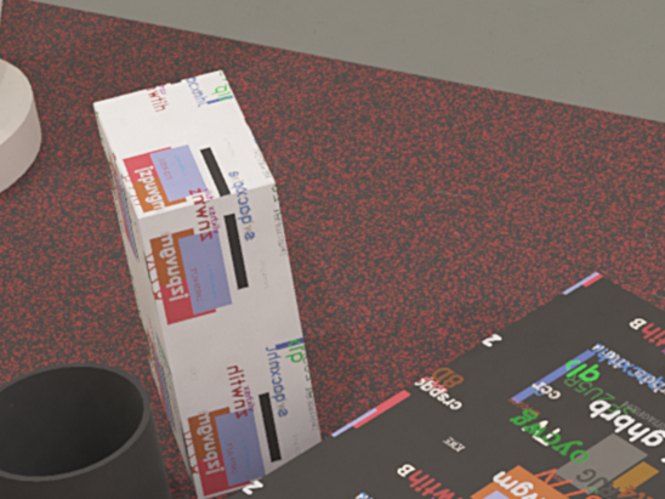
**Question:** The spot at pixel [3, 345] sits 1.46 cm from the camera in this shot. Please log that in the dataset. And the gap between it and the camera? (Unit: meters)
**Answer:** I think there's been a mix-up: it looks like 1.46 meters, not 1.46 cm.

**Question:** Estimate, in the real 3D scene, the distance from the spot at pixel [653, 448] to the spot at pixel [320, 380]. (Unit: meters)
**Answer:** approximately 0.22 meters

